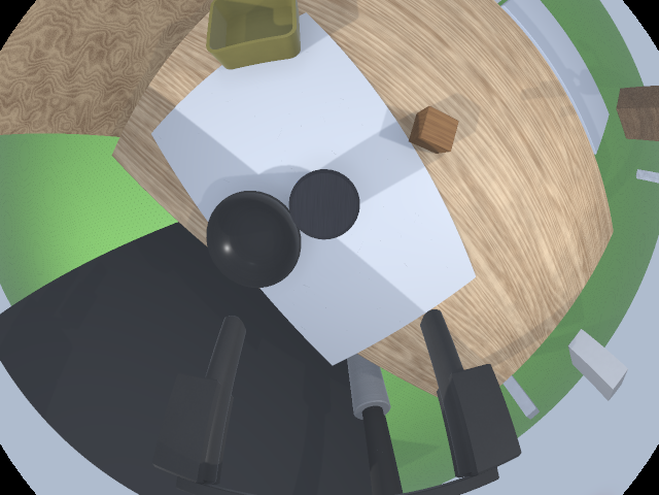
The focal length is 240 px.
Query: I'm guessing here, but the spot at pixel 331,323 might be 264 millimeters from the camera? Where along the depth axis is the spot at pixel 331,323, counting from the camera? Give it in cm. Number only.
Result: 40.9
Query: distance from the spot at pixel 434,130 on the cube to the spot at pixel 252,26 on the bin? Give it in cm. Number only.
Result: 33.1
